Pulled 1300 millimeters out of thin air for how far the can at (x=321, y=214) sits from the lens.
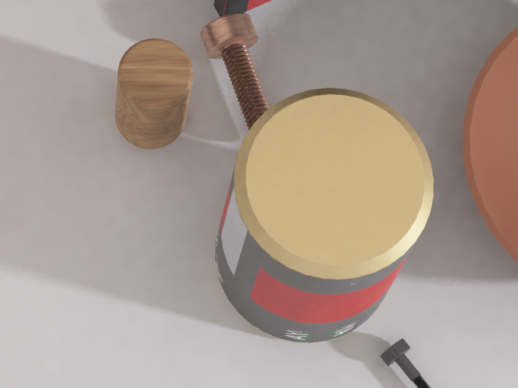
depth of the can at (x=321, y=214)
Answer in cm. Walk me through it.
Actual size ≈ 7.1 cm
Opposite edges: (228, 192), (417, 239)
Apparent size = √((417 - 228)² + (239 - 192)²) = 195 px
Focal length ≈ 2230 px
Depth = focal length × actual size / apparent size = 2230 × 7.1 / 195 = 81.2 cm
